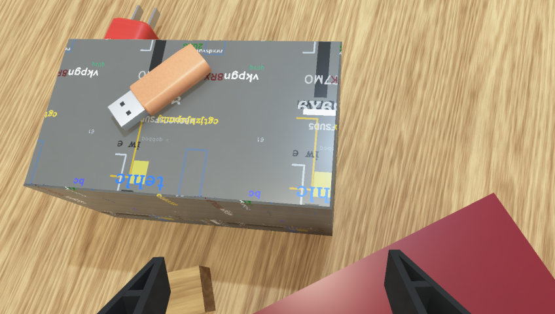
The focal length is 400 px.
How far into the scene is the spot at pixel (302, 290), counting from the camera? 16 centimeters
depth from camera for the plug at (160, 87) 16.1 centimeters
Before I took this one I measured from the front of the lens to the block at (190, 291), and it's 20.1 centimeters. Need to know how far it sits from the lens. 20.1 centimeters
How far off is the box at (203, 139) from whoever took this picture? 16.3 centimeters
